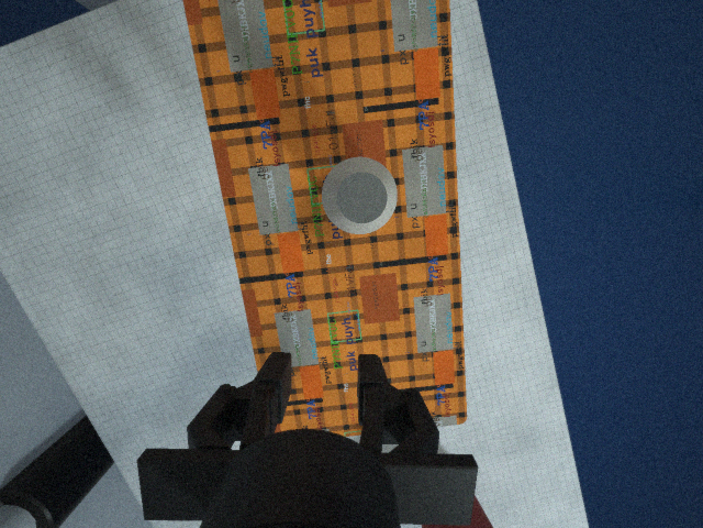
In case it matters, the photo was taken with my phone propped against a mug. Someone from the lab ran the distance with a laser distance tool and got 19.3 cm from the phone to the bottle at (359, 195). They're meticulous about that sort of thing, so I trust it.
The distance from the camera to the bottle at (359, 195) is 19.3 cm.
